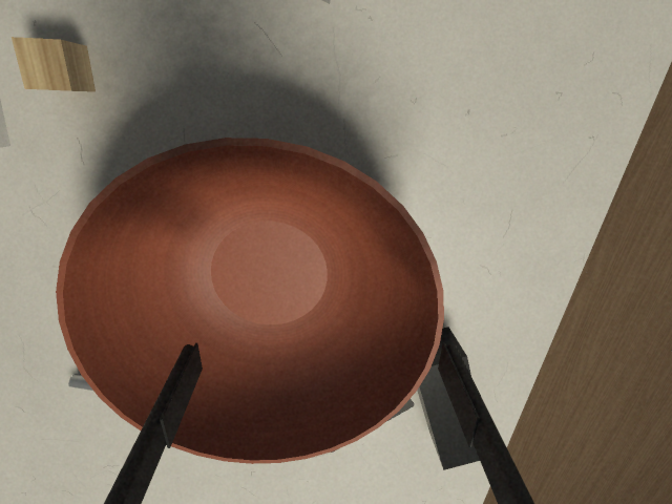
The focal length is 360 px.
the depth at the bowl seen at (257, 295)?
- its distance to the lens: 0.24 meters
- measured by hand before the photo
0.24 meters.

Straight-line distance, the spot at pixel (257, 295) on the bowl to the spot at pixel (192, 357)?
0.095 meters.

